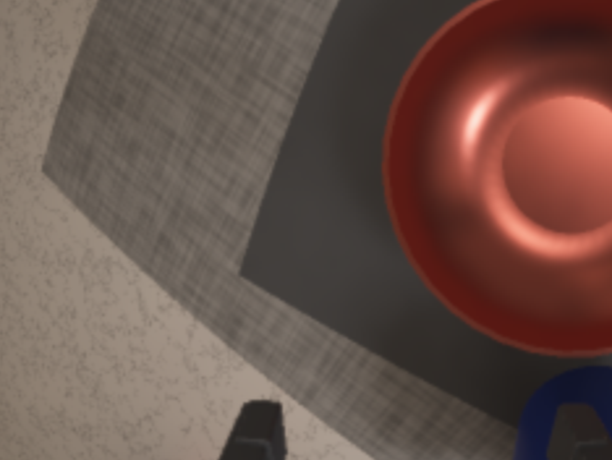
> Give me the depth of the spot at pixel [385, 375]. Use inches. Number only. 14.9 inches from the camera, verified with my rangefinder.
14.9
